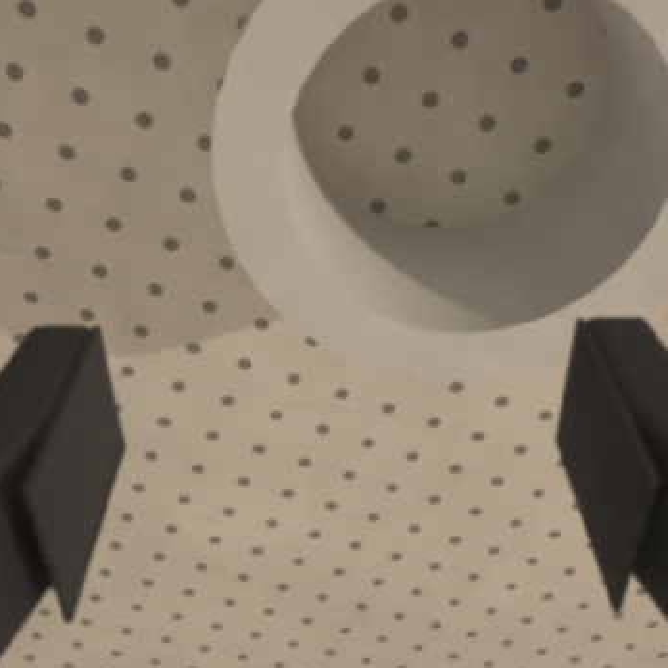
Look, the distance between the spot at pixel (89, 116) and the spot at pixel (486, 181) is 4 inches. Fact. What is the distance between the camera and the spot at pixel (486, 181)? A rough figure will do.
around 8 inches
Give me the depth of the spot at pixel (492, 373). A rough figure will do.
around 7 inches
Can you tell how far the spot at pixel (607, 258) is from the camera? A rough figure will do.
around 7 inches
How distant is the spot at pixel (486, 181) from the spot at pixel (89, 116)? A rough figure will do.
4 inches
